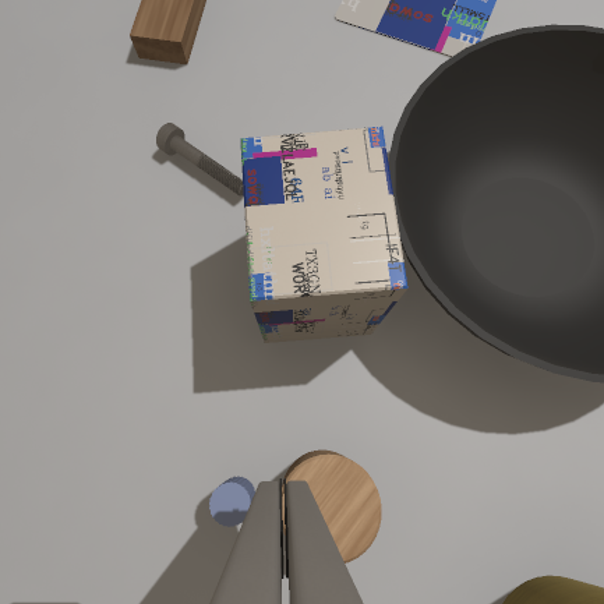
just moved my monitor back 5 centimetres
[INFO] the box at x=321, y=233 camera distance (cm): 15
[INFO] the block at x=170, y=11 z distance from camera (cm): 25
